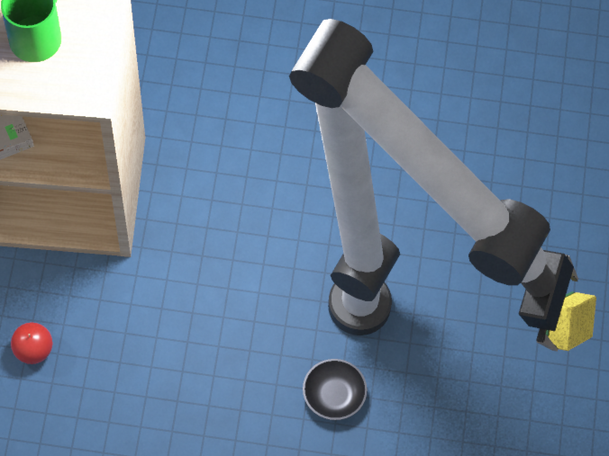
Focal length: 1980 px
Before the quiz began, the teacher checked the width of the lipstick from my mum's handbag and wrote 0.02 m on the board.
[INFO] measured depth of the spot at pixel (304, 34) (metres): 3.39
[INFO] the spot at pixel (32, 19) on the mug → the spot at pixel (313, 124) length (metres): 0.66
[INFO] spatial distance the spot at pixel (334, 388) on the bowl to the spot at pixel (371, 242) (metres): 0.33
